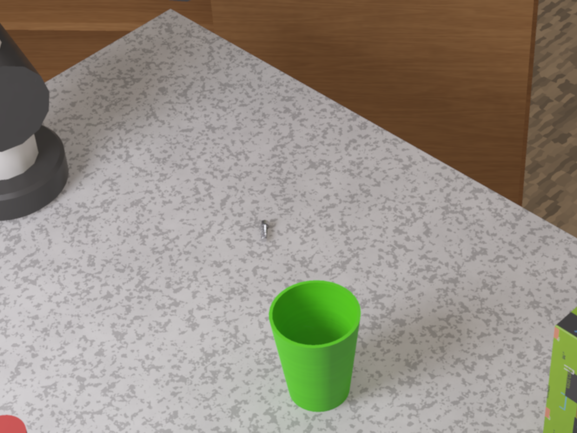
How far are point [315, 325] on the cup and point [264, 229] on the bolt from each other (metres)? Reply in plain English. About 0.18 m apart.
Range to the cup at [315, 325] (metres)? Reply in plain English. The camera is 1.23 m from the cup at [315, 325].
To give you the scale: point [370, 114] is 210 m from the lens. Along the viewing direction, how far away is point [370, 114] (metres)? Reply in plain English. Roughly 2 m. The 210 m figure must have the wrong number or unit.
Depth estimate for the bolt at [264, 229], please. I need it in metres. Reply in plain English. The depth is 1.38 m.
